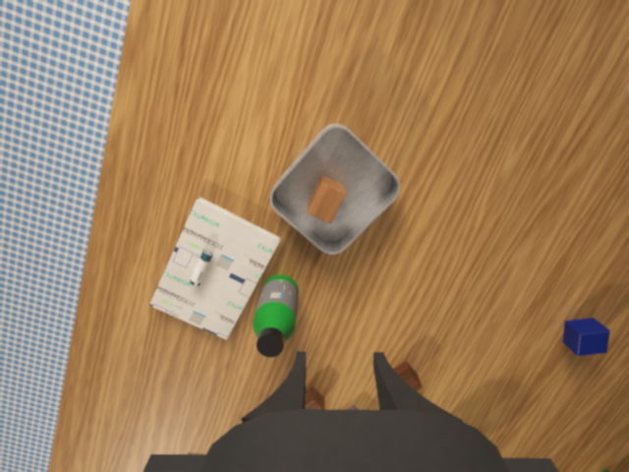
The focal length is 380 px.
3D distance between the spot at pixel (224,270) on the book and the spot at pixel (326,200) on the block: 18 centimeters
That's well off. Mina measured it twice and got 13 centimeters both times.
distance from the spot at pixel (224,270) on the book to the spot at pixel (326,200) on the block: 13 centimeters
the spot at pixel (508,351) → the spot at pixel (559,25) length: 32 centimeters
